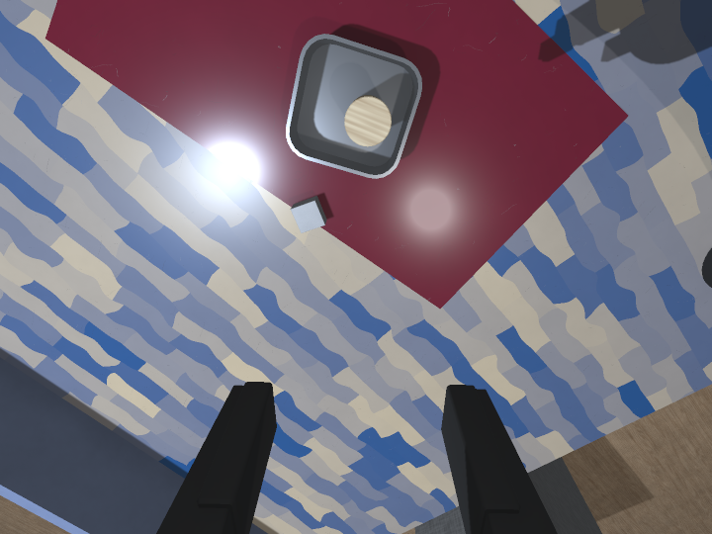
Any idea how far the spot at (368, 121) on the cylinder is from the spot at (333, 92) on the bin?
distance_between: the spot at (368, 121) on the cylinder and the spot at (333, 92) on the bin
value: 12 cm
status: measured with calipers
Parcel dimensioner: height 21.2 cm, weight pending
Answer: 12 cm
